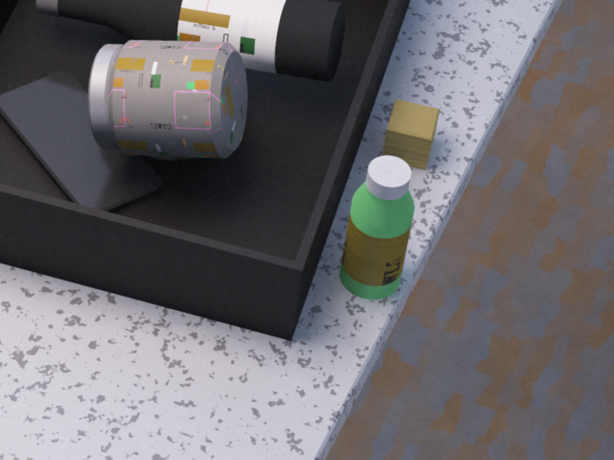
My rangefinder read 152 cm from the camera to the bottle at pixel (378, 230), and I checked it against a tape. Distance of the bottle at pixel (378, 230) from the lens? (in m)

The distance between the lens and the bottle at pixel (378, 230) is 1.52 meters.

